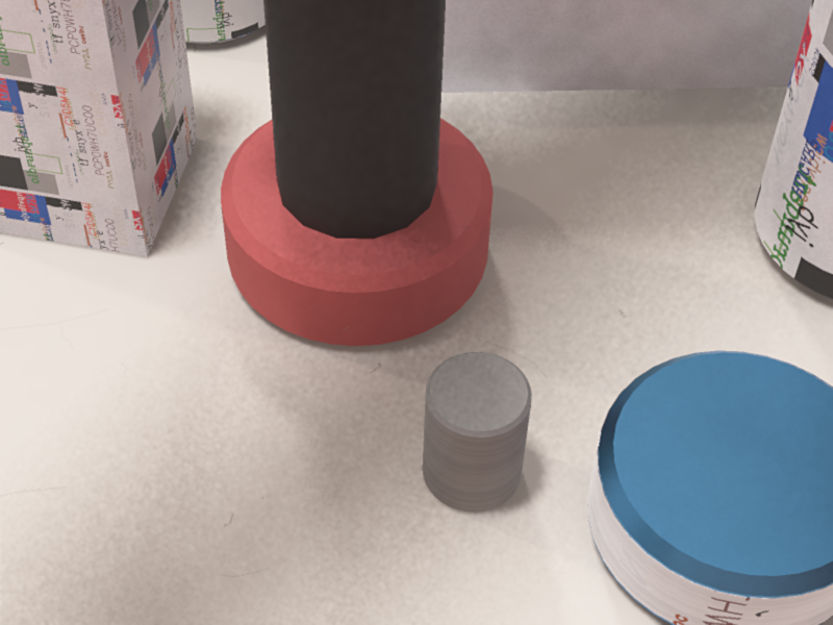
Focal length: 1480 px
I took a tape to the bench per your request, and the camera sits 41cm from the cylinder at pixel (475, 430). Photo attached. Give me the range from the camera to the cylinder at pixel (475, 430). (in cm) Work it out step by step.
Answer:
Depth ≈ 41.0 cm (your figure)
No estimate is needed, so the answer is 41.0 cm.
